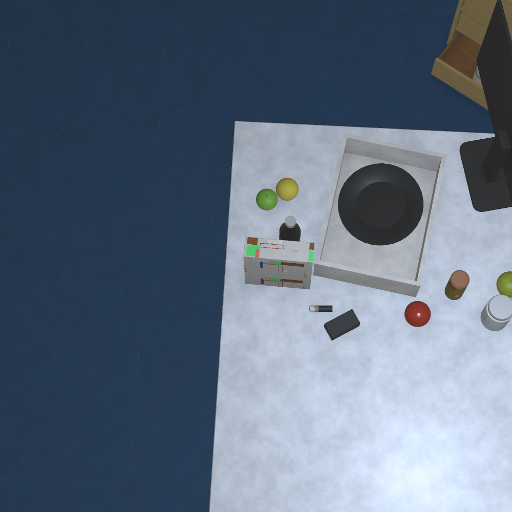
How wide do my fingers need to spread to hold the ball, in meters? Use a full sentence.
The physical width of the ball comes out to 0.06 metres.

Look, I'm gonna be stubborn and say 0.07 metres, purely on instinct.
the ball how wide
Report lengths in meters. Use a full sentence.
The physical width of the ball comes out to 0.06 metres.

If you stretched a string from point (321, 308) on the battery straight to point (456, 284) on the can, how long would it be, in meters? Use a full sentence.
As the crow flies, point (321, 308) on the battery to point (456, 284) on the can is 0.39 metres.

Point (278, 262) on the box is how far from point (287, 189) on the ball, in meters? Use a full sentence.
From point (287, 189) on the ball to point (278, 262) on the box it is 0.33 metres.

